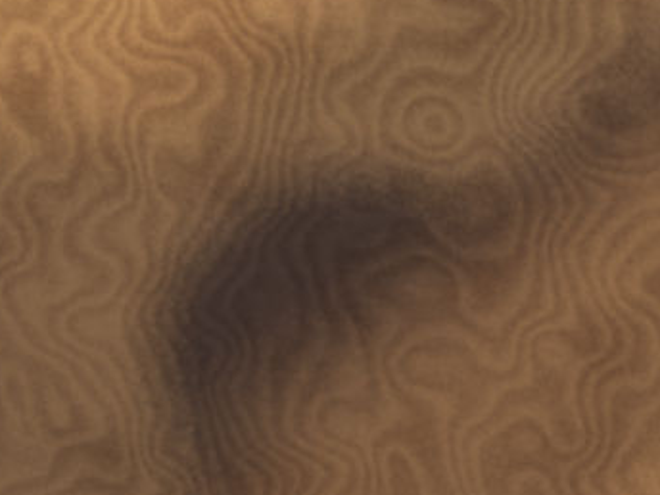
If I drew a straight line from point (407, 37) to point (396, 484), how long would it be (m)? 0.21m
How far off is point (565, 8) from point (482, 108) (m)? 0.06m
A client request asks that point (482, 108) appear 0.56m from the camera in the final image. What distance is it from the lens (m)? 1.47m
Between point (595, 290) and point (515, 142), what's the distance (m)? 0.07m
